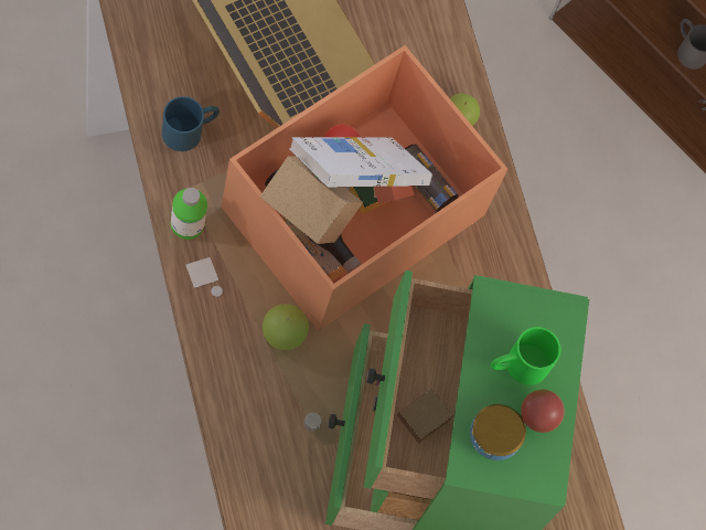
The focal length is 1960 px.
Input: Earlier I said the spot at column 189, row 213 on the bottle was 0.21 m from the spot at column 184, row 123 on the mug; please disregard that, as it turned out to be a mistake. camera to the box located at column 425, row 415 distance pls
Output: 3.23 m
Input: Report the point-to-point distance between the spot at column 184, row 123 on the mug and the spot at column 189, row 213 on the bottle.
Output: 0.25 m
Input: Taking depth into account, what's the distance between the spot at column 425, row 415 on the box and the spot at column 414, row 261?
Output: 0.49 m
